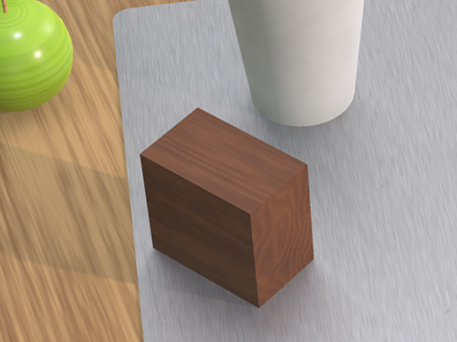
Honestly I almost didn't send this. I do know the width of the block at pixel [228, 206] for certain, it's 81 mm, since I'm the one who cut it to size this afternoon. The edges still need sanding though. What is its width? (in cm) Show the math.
True span ≈ 8.1 cm (as stated)
So the width is 8.1 cm.
